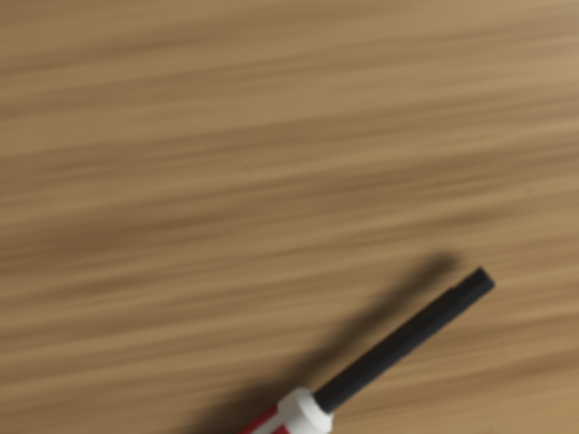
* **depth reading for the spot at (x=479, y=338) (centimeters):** 26
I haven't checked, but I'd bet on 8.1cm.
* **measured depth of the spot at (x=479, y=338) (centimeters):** 26
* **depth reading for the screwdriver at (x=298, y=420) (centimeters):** 24.6
